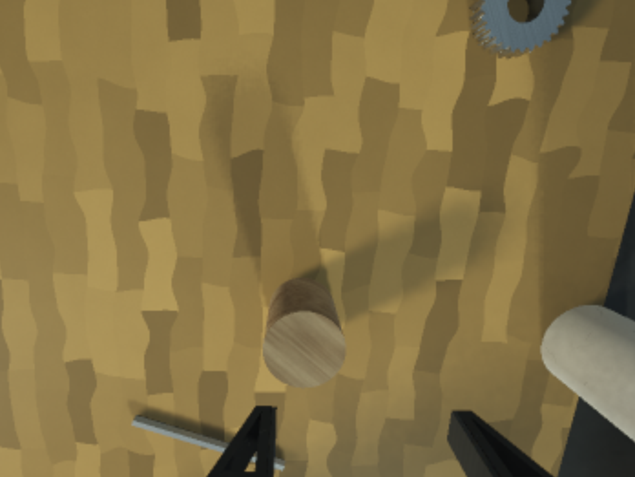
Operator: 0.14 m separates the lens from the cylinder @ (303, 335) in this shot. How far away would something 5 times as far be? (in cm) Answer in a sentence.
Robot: It works out to 70 centimetres.
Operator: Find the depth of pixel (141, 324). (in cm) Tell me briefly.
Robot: 17.9 centimetres from the camera.
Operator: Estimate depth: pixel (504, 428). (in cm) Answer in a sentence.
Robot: The depth is 20 centimetres.
